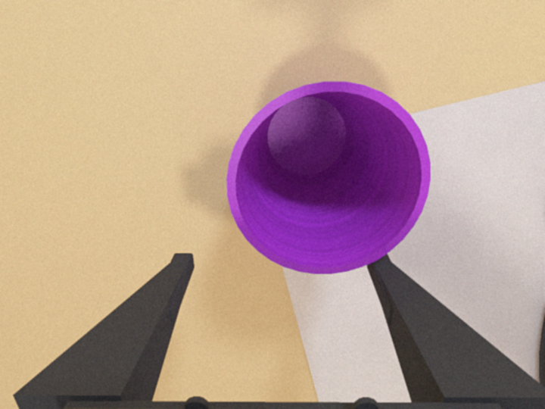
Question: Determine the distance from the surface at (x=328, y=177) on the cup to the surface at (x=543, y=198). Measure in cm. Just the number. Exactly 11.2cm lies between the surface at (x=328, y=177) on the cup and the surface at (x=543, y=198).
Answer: 11.2

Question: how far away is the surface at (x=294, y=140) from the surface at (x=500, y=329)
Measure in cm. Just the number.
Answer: 16.7

